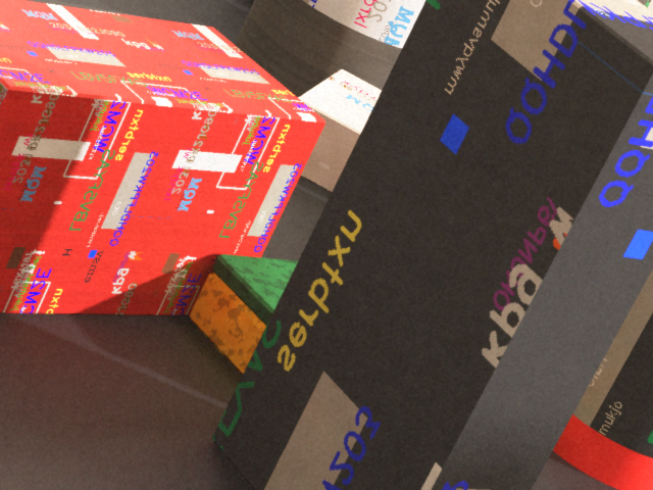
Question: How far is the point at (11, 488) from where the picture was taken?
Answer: approximately 23.9 inches

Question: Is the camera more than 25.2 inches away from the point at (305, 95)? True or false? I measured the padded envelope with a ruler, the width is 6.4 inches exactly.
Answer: true

